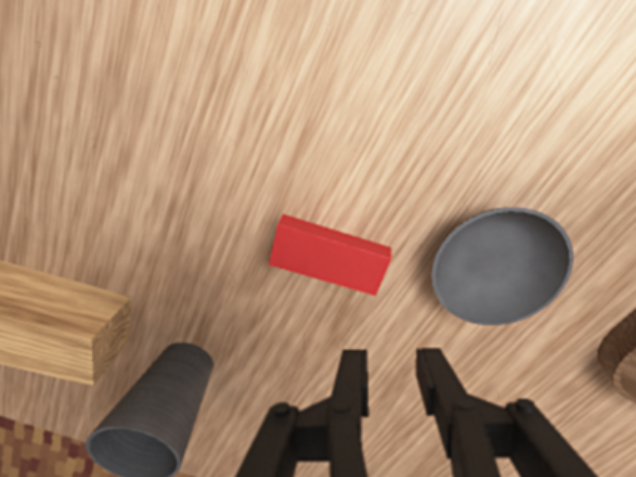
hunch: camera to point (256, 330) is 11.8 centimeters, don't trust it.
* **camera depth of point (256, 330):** 39.3 centimeters.
